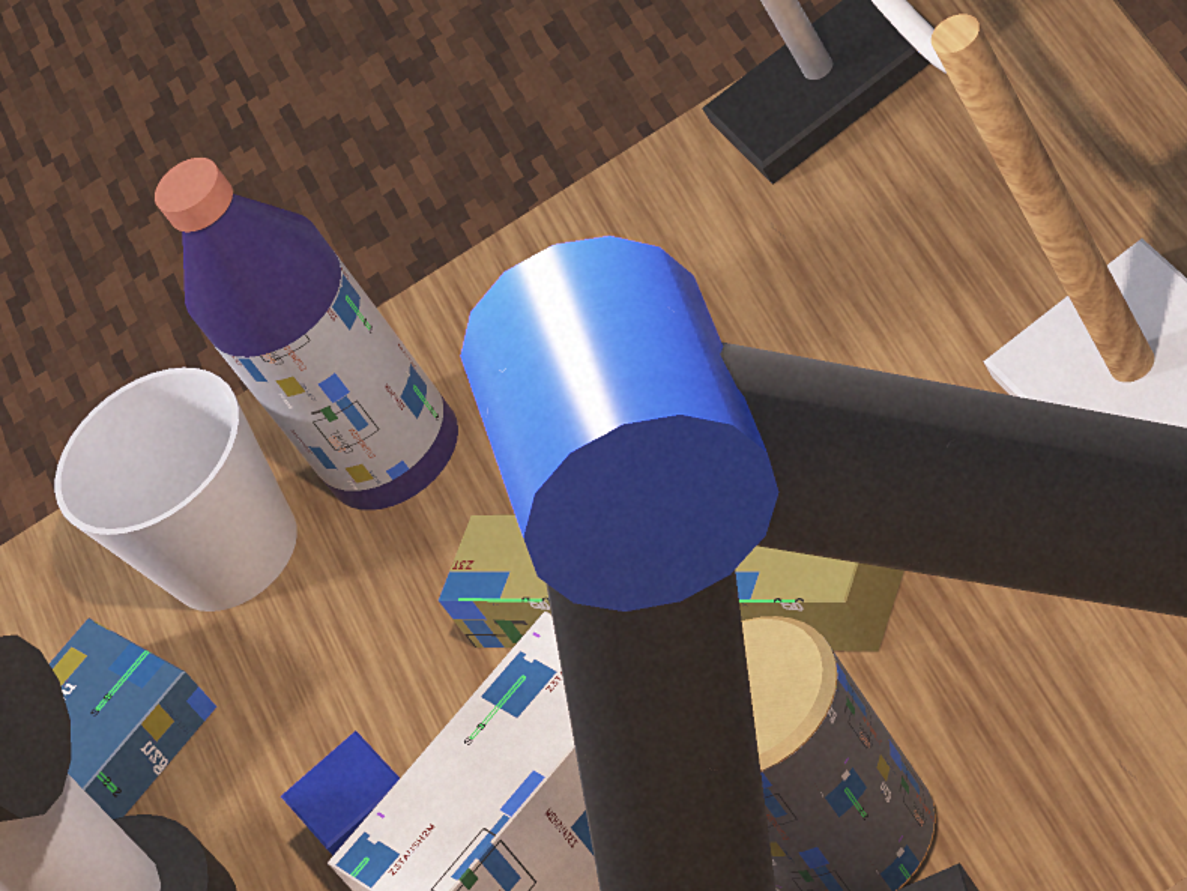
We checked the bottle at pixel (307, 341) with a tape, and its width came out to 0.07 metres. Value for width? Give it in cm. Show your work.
True size = 7.0 cm, as given
Answer: 7.0 cm
